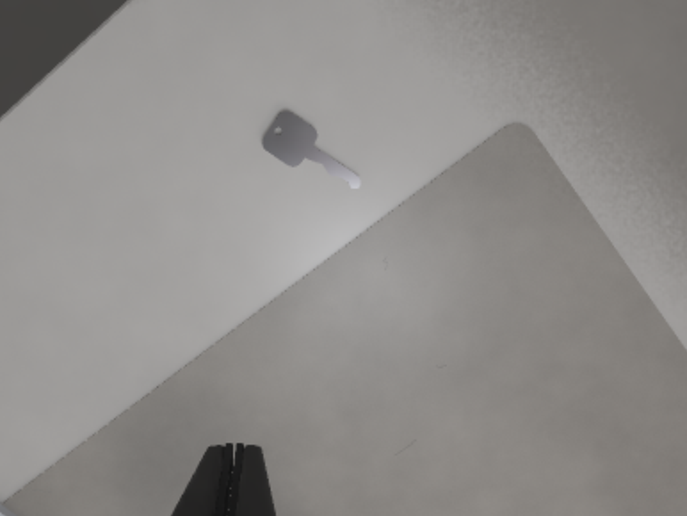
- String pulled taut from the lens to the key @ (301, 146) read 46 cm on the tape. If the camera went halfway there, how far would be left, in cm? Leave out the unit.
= 23
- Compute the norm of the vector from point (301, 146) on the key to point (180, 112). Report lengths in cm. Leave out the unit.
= 7.2
